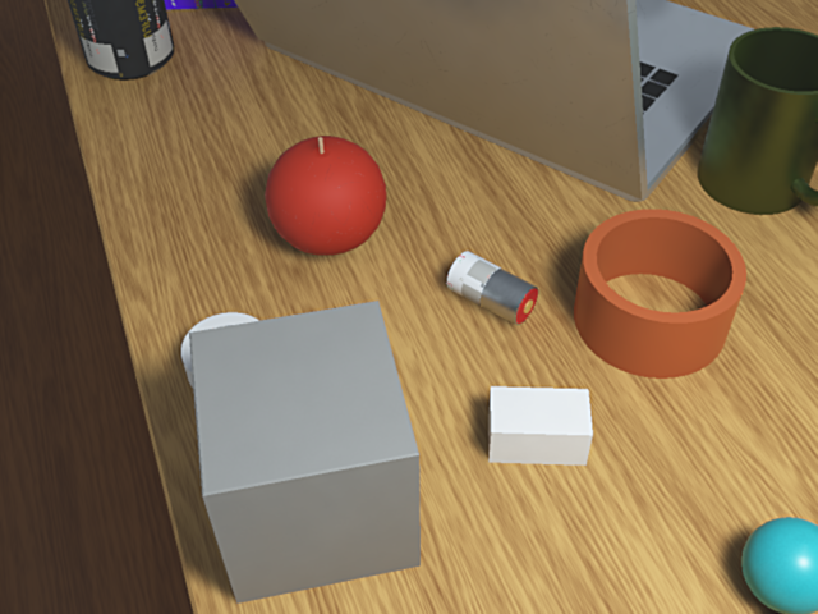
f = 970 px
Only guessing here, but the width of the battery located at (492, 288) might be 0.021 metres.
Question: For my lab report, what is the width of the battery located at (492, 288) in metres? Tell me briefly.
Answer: About 0.025 metres.

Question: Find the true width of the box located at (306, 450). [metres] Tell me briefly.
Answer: Just about 0.09 metres.

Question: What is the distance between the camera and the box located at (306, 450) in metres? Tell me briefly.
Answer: That's 0.407 metres.

